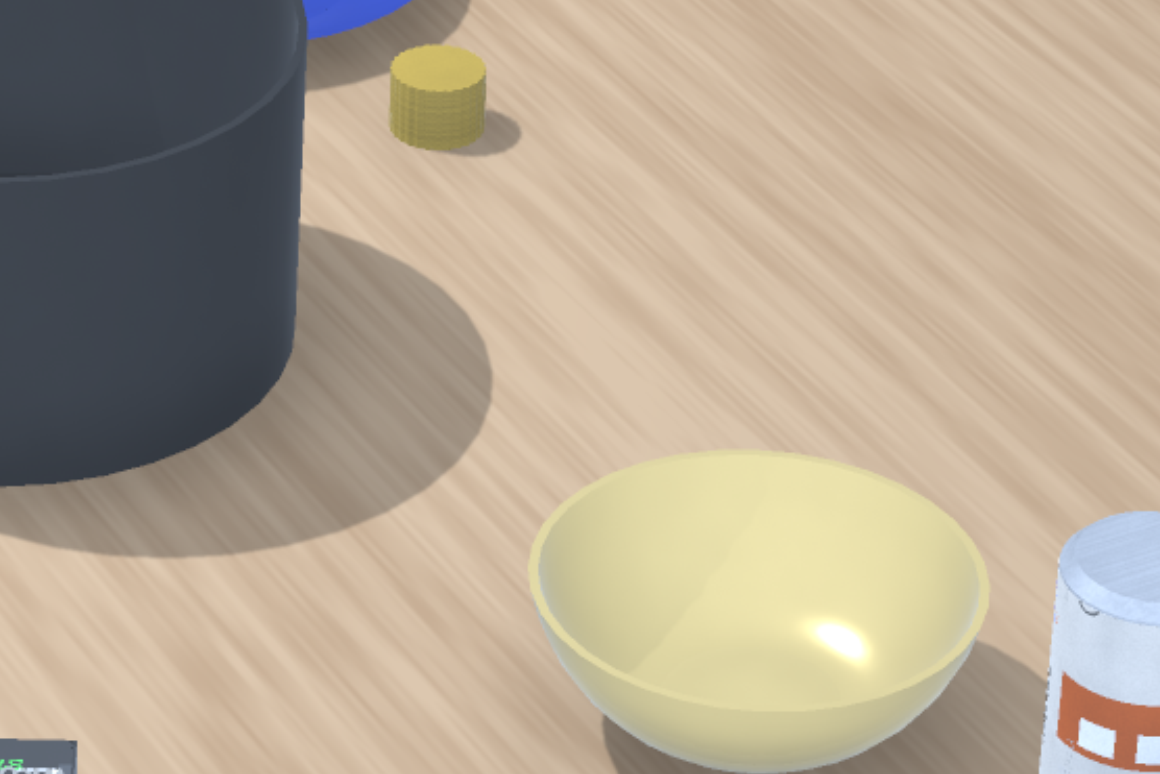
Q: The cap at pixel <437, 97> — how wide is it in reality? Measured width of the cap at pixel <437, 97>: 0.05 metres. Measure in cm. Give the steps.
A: True size ≈ 5.0 cm (from the question)
No estimate is needed, so the answer is 5.0 cm.
